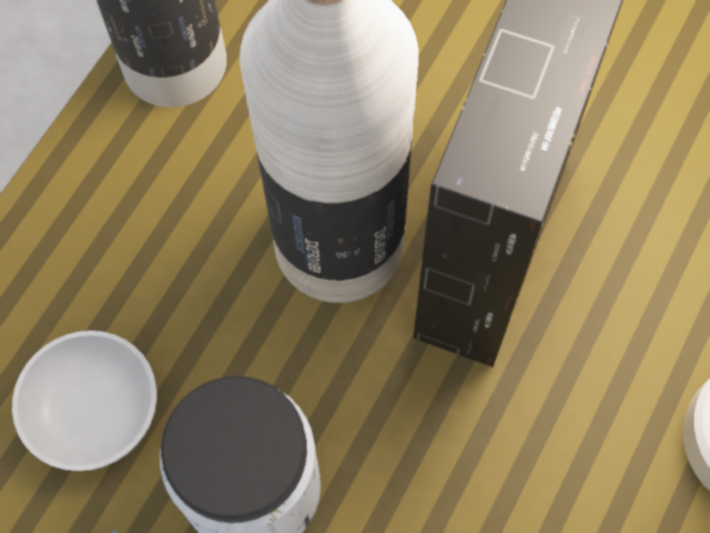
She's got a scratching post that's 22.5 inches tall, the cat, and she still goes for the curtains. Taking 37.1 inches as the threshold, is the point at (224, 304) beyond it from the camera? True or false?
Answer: false
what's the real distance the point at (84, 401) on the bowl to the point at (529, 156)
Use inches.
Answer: 13.7 inches
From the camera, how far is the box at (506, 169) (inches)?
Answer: 21.6 inches
